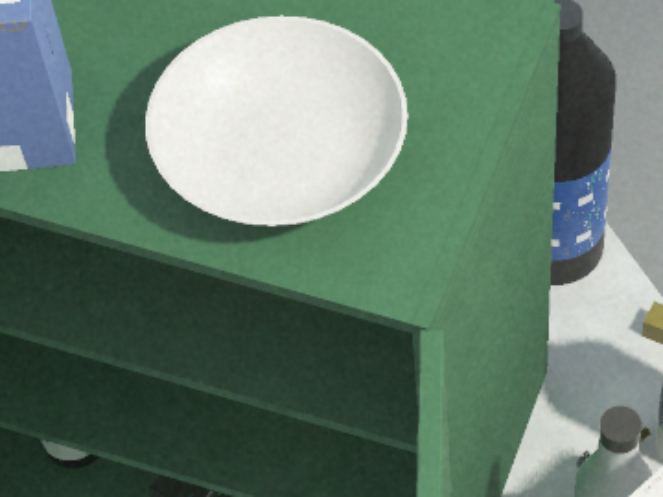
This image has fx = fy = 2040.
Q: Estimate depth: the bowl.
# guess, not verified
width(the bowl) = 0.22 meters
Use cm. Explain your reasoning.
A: True size ≈ 15.8 cm
Edge pixels: (146, 121), (406, 121)
Apparent size = 406 − 146 = 260 px
Distance from the camera = focal length × true size ÷ apparent size = 2040 × 15.8 ÷ 260 = 124.0 cm
